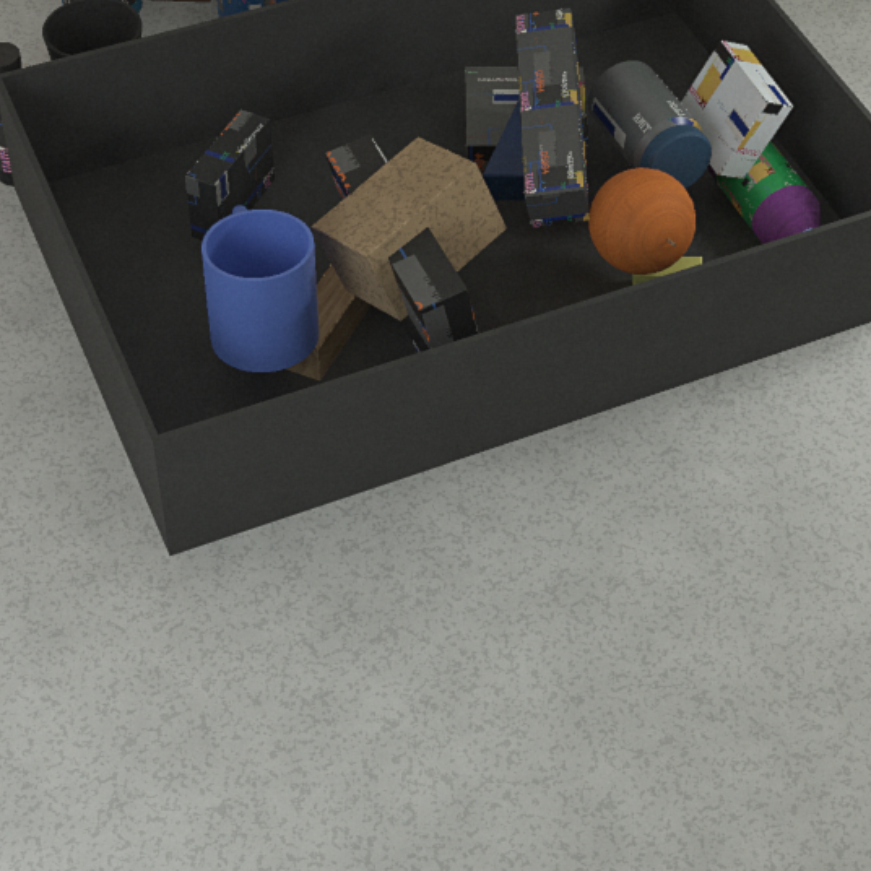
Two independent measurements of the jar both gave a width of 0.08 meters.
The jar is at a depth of 2.28 meters.
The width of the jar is 0.08 meters.
